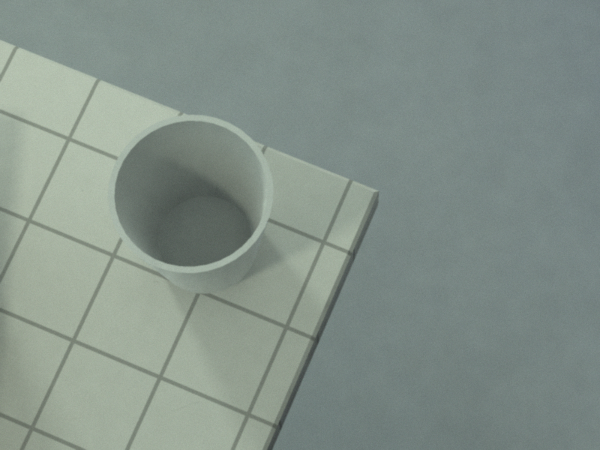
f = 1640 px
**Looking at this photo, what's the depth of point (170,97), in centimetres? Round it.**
181 cm

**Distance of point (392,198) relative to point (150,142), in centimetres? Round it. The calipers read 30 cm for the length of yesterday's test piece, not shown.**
101 cm

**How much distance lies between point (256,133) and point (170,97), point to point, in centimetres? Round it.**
10 cm

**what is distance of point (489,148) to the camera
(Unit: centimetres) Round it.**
178 cm

